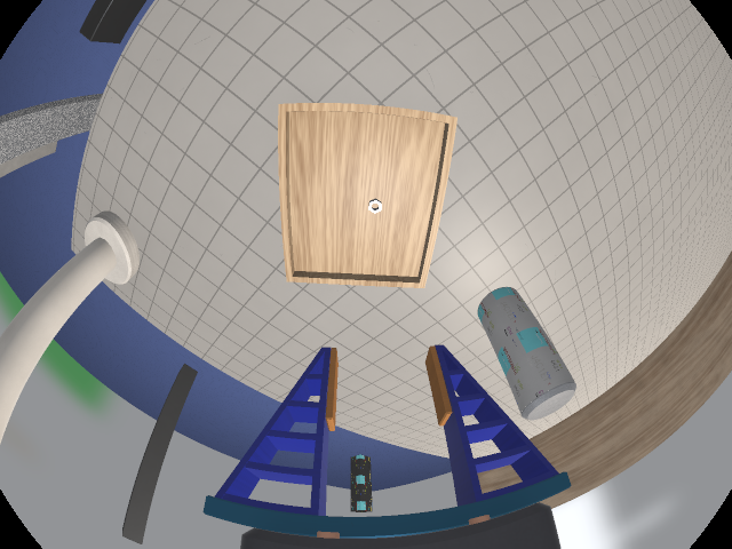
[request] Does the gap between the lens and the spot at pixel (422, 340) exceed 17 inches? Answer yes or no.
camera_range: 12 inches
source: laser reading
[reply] no
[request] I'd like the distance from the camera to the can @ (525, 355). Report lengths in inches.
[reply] 7.4 inches
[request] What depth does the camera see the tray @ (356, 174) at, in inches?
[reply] 7.7 inches
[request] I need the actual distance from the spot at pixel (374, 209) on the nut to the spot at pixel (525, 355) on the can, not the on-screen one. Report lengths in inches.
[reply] 7 inches
